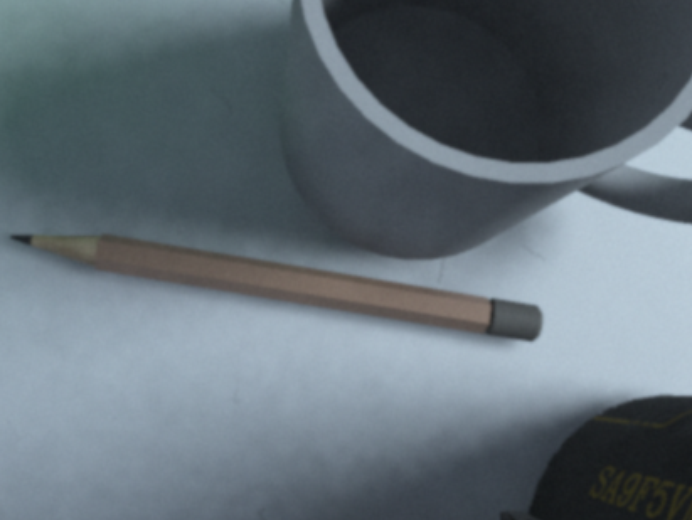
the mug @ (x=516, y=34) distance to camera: 8.1 inches
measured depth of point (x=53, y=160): 7.9 inches
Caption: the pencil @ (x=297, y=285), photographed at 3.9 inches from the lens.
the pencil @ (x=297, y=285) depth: 3.9 inches
